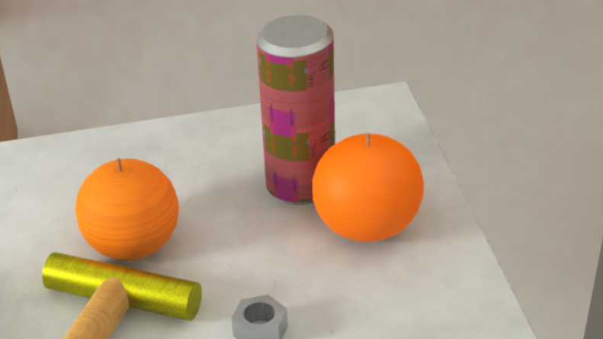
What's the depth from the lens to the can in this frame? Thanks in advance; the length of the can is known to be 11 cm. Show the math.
Physical span ≈ 11.0 cm (your figure)
Edge pixels: (294, 15), (297, 203)
Span in pixels = sqrt((297 - 294)^2 + (203 - 15)^2) = 188 px
Focal length ≈ 1100 px
Distance from the camera = focal length * physical span / span in pixels = 1100 * 11.0 / 188 = 64.4 cm
